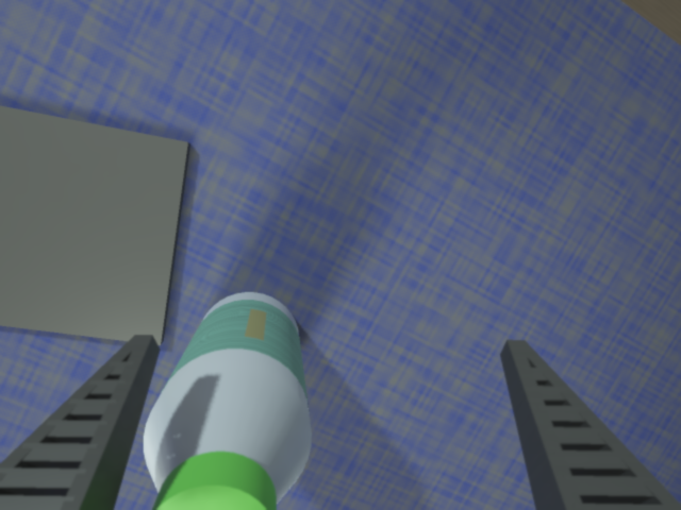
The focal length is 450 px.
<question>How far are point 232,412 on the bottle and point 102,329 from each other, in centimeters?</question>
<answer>Around 12.6 cm.</answer>
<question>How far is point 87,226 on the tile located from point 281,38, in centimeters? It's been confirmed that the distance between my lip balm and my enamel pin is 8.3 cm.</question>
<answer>Around 12.7 cm.</answer>
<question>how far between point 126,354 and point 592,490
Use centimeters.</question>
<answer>Around 10.4 cm.</answer>
